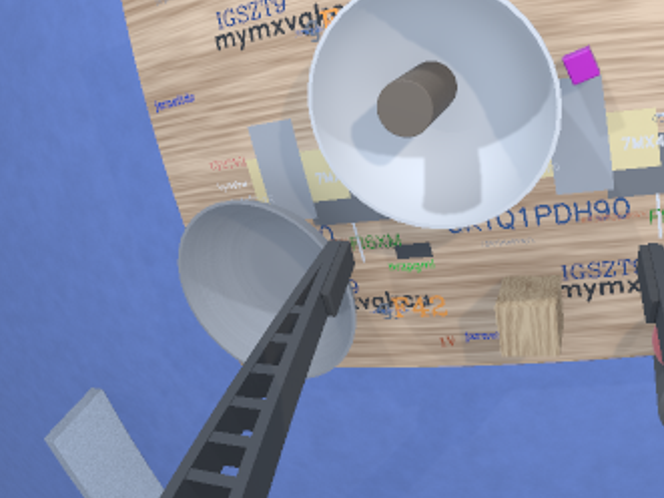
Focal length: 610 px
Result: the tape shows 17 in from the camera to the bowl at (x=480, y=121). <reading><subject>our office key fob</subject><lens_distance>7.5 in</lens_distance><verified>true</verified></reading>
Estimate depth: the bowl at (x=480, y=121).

17 in

